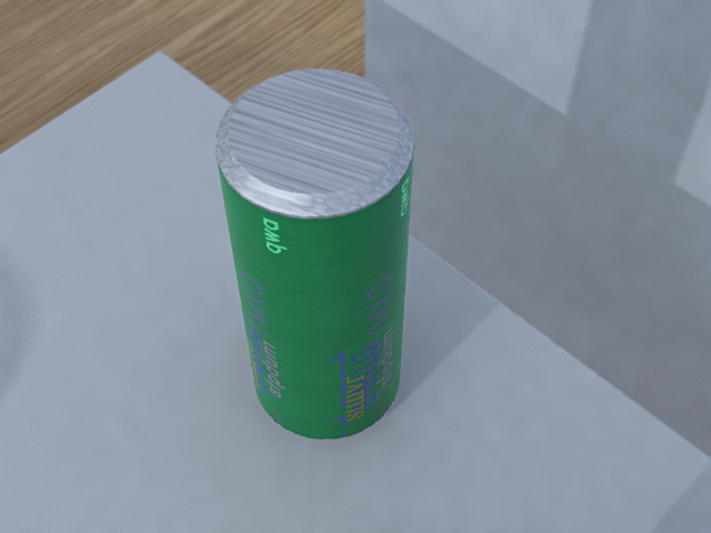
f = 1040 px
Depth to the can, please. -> 27.3 centimetres
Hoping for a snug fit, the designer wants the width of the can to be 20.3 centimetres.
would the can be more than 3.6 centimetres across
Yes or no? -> yes
